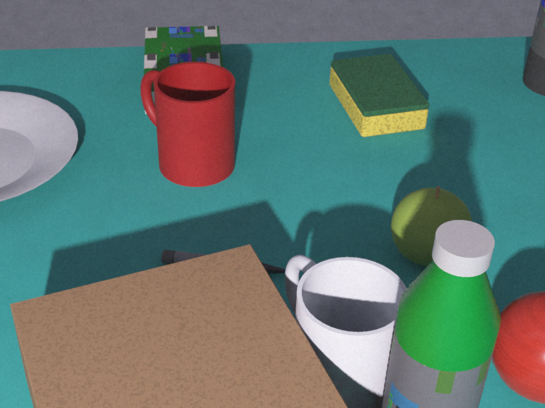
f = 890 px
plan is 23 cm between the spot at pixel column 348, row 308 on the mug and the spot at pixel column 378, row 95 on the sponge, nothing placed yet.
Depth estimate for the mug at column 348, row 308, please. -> 60.5 cm.
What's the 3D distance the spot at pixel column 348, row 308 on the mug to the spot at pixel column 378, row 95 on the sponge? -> 30 cm.
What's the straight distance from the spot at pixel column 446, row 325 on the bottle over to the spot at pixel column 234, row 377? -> 12.8 cm.
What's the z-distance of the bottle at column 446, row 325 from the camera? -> 46.5 cm.
